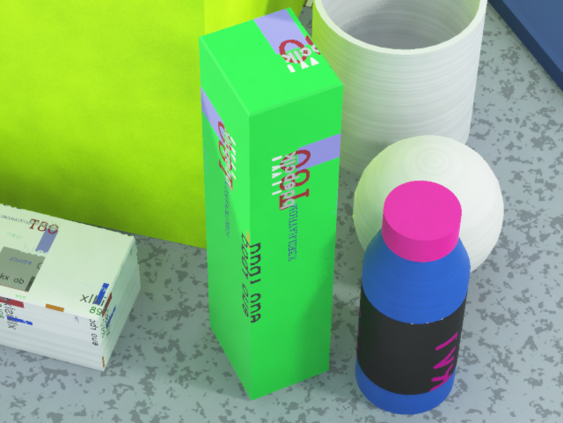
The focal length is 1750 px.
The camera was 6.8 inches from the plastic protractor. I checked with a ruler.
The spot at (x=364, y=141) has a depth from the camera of 32 inches.
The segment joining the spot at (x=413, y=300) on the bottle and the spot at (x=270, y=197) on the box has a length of 3 inches.
